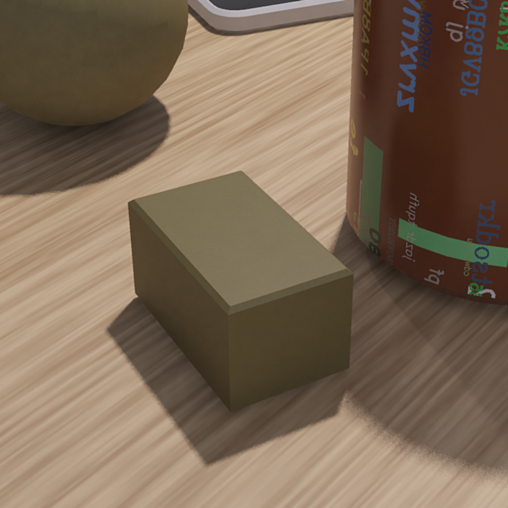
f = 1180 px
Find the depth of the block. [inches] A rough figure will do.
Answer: 9 inches
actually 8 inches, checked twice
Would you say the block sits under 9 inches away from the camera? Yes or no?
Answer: Yes
